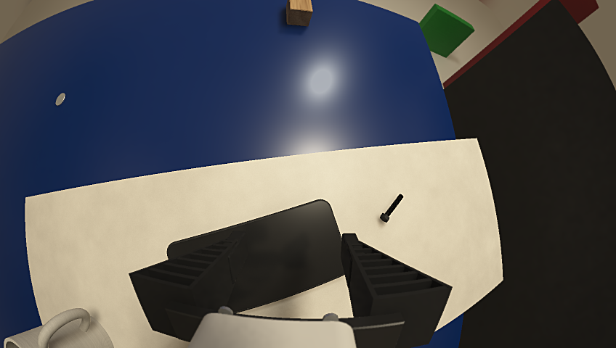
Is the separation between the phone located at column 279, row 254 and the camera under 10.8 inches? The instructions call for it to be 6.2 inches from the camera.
Yes.
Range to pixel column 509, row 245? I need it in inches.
13.7 inches.
